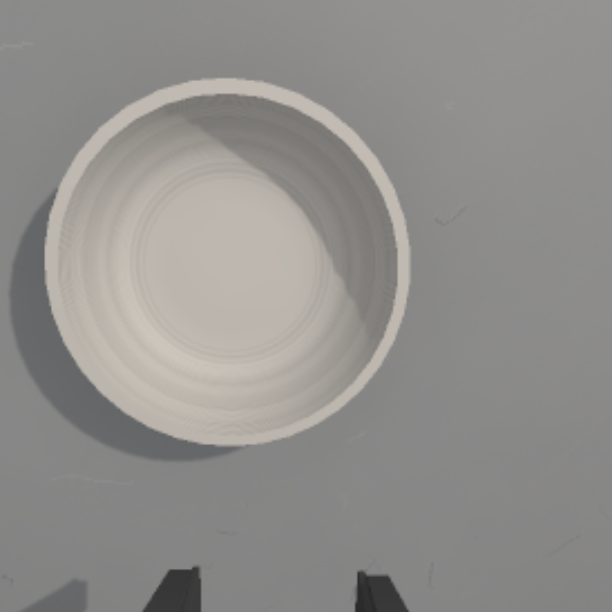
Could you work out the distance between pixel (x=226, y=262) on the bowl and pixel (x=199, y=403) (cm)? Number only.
4
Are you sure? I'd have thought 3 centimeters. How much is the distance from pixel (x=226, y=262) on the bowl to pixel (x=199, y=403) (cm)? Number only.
4
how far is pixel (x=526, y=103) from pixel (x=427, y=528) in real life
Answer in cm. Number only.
13
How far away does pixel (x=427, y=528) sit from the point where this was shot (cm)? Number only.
21
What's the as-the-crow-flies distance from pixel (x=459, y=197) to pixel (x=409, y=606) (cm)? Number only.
14
